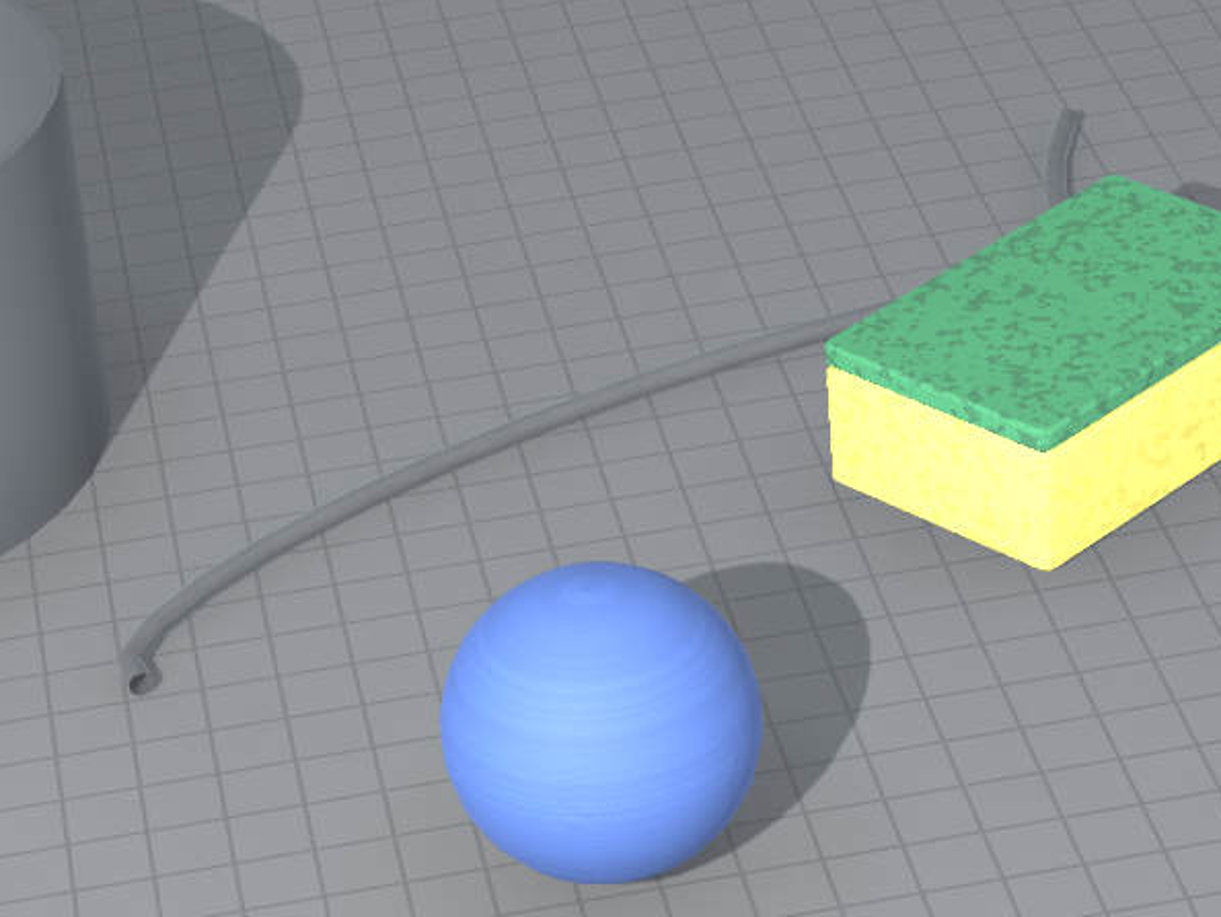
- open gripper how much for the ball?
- 6.5 centimeters
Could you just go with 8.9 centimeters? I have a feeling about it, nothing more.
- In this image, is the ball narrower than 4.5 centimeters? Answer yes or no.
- no
